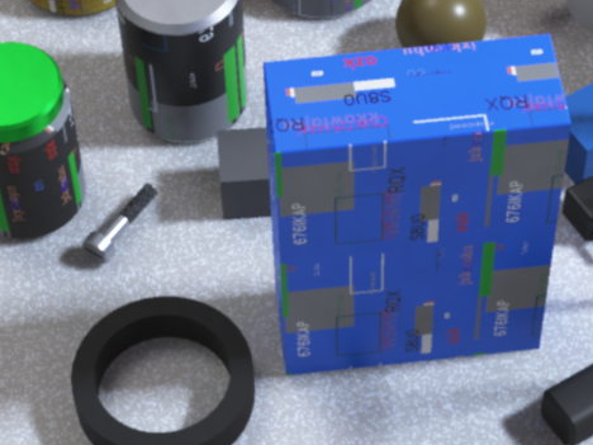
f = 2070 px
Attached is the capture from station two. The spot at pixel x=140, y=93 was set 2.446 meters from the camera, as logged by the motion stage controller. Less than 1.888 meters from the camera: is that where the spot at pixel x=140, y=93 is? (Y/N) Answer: N
